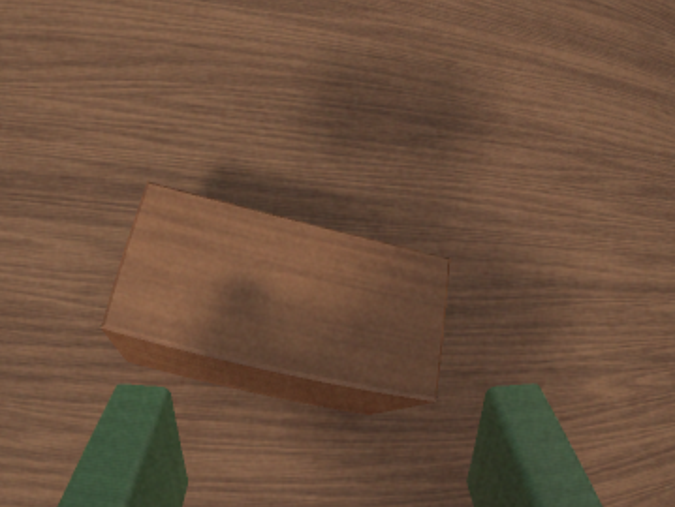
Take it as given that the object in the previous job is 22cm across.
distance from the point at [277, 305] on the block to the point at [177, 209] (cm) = 3.7
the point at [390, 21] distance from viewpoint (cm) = 26.9
